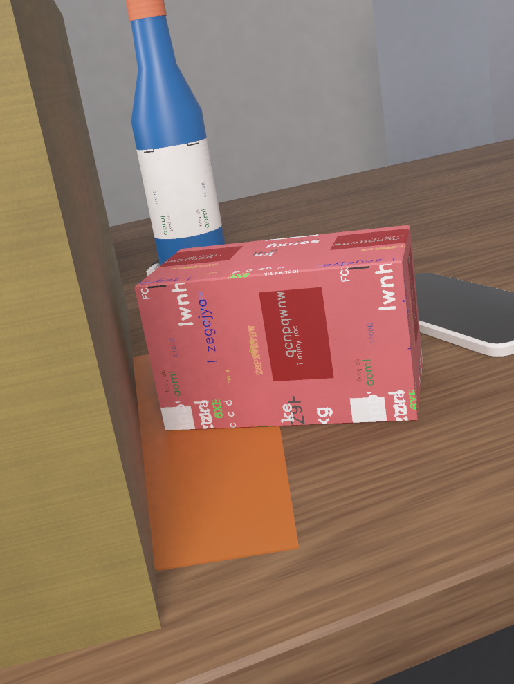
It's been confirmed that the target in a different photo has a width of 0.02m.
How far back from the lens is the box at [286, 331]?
0.368m
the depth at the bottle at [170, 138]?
0.642m
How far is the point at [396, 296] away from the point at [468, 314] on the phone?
0.139m
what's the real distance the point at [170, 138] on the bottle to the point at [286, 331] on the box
0.327m
